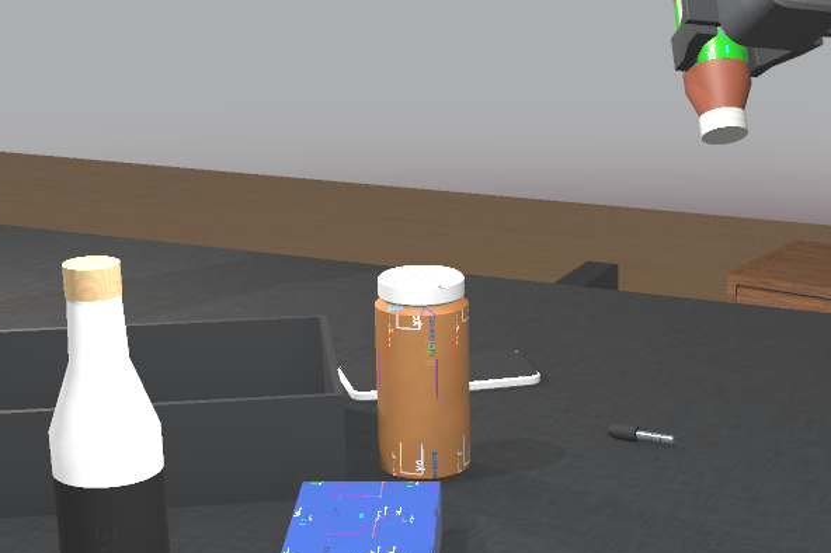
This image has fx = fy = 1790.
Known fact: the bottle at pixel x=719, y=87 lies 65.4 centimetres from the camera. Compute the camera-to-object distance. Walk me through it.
Distance from the camera = 65.4 cm, as given
So the depth is 65.4 cm.
